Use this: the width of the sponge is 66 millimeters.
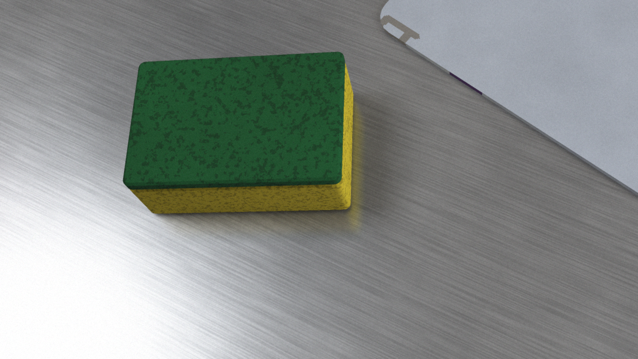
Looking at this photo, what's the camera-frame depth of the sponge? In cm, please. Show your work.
True size = 6.6 cm, as given
Opposite edges: (236, 57), (239, 211)
Apparent size = √((239 − 236)² + (211 − 57)²) = 154 px
Focal length ≈ 830 px
Depth = focal length × true size / apparent size = 830 × 6.6 / 154 = 35.6 cm
